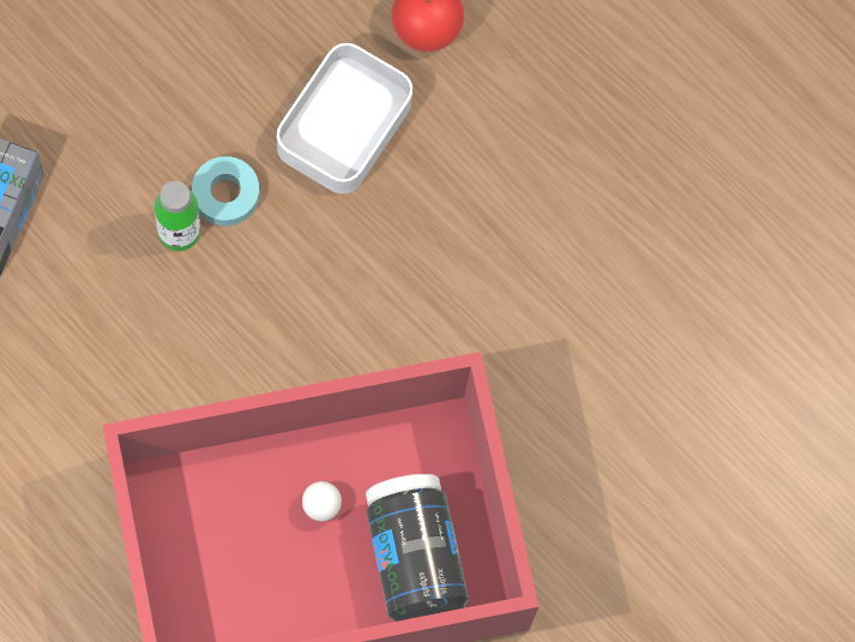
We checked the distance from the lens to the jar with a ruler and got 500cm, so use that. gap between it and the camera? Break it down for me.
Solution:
Distance ≈ 500.0 cm (from the question)
Answer: 500.0 cm
